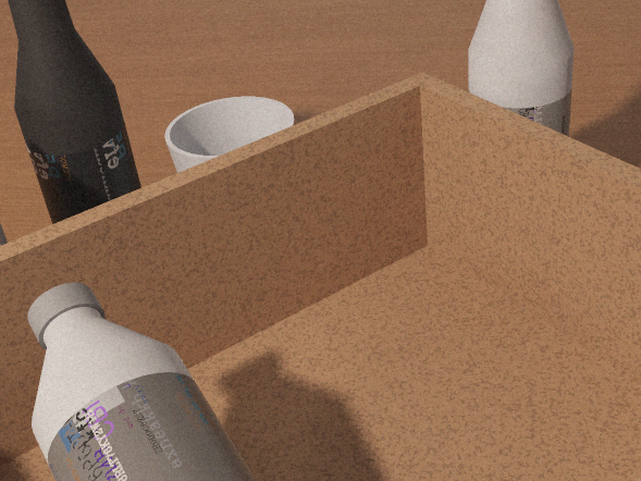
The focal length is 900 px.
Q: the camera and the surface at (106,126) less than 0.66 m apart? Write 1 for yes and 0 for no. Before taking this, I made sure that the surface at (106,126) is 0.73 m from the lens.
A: 0
